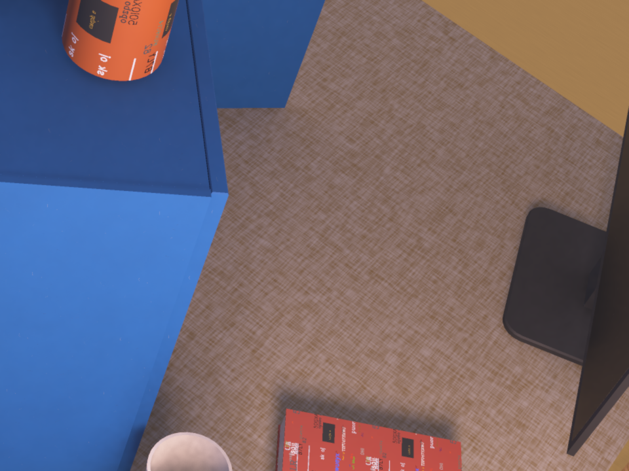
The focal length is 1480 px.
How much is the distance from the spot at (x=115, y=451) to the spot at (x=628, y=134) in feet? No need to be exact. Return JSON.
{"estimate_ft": 3}

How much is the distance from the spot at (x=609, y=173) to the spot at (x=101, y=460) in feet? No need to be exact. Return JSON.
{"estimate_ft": 3}

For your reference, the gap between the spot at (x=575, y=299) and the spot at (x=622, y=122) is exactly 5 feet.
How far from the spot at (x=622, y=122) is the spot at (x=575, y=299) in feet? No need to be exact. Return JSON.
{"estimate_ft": 5}

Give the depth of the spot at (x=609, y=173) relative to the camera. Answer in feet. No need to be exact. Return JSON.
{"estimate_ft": 7}

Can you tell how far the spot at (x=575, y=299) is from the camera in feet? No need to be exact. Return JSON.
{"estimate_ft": 6}

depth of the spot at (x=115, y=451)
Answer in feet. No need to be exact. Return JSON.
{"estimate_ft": 5}

